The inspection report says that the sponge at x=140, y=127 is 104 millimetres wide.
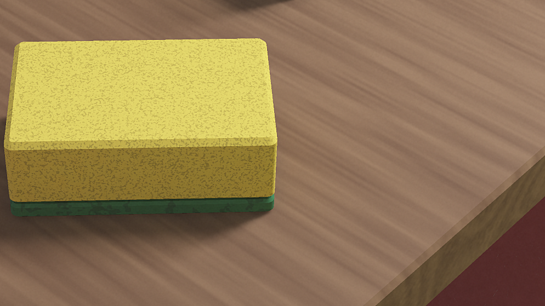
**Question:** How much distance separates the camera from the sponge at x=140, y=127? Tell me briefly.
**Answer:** 549 millimetres from the camera.

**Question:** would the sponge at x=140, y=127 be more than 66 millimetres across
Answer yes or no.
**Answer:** yes

